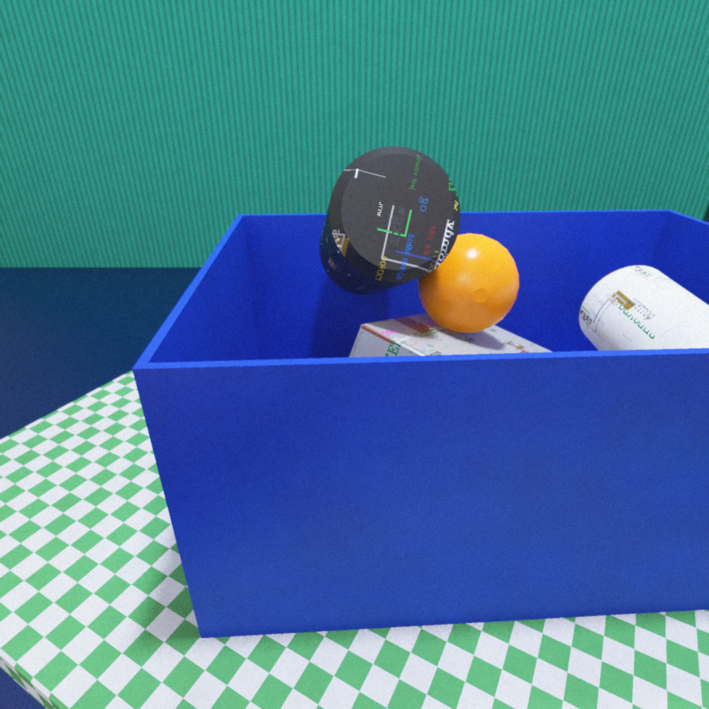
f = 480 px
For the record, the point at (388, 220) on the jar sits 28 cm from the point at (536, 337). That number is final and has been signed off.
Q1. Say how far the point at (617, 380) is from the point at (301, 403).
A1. 12.8 cm

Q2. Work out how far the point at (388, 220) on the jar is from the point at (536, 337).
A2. 28 cm

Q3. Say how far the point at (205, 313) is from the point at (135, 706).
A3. 20 cm

